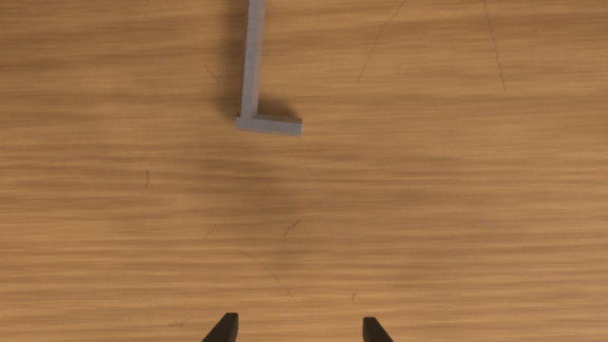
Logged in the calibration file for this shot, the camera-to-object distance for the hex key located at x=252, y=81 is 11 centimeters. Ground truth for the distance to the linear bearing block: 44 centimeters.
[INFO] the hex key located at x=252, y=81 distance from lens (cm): 11
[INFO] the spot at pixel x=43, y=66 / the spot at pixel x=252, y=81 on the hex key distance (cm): 5.1
